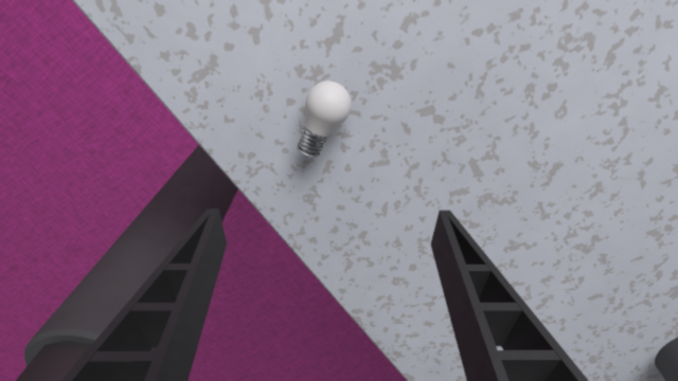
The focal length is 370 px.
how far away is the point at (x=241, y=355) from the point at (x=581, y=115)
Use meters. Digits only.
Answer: 1.657
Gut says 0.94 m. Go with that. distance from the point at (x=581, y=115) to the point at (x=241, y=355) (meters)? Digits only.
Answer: 1.657
